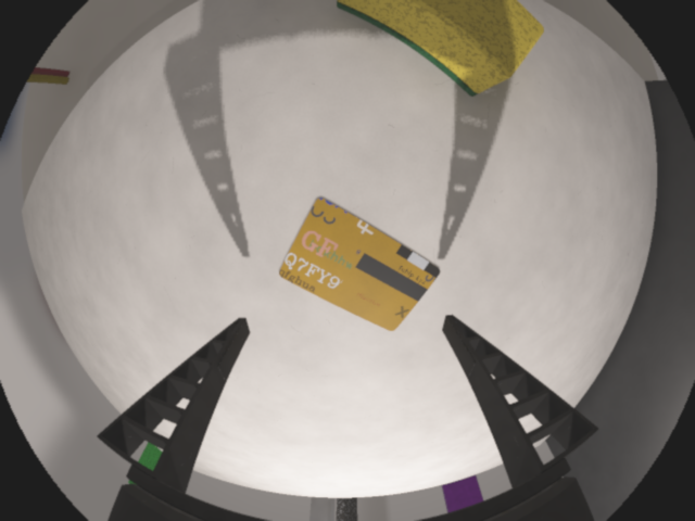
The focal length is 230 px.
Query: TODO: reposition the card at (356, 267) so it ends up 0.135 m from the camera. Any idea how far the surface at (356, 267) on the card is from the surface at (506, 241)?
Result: 0.103 m.
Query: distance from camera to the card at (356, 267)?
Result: 0.133 m.
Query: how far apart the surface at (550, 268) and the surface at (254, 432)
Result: 0.363 m.
